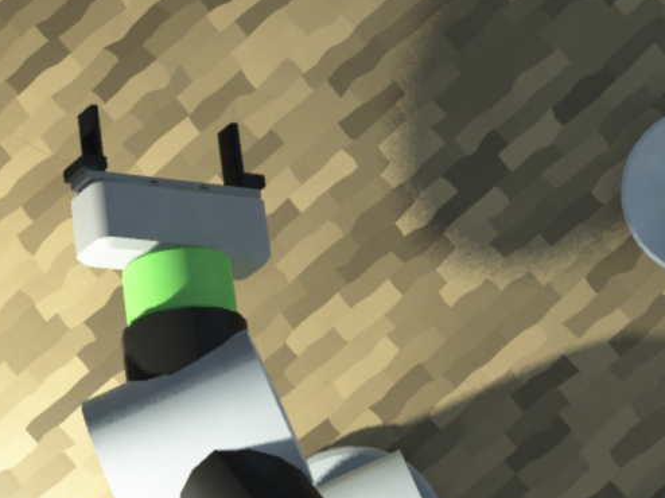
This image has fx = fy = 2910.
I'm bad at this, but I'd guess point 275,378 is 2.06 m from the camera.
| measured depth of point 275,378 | 1.95 m |
